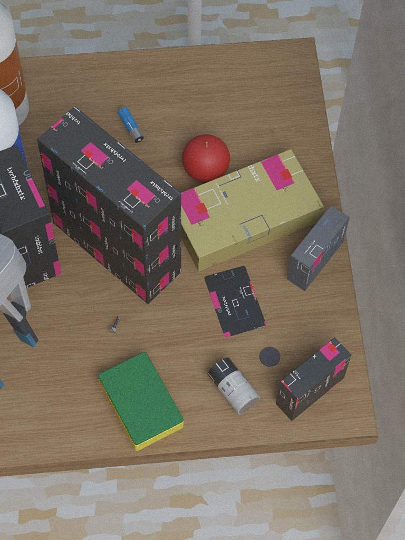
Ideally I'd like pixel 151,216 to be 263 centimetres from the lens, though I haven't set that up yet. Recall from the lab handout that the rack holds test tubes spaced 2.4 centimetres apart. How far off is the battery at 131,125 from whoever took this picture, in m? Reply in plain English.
It's roughly 1.67 m from the lens.
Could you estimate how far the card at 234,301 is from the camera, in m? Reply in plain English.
I'd say 1.58 m.
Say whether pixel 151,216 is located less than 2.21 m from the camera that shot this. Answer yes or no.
yes
